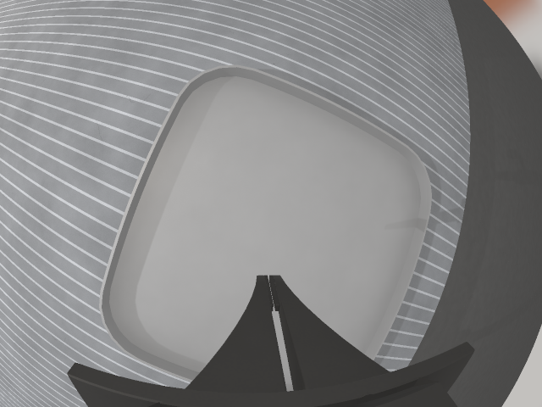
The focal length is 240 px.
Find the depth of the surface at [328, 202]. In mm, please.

211 mm

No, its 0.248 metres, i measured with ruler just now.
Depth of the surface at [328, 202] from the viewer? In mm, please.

248 mm

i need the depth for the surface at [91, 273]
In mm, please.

200 mm

